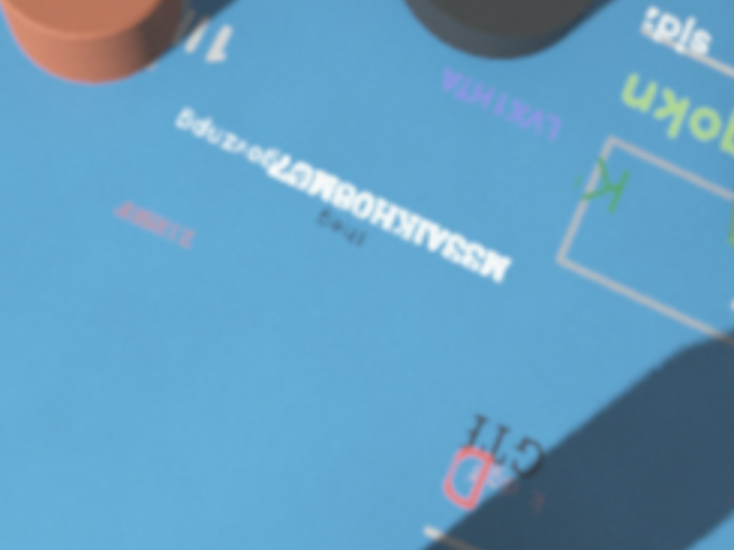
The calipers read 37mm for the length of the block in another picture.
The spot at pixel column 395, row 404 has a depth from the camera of 377mm.
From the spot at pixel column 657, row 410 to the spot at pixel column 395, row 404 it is 73mm.
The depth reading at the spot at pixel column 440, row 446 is 376mm.
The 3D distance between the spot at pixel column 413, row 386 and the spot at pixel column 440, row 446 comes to 18mm.
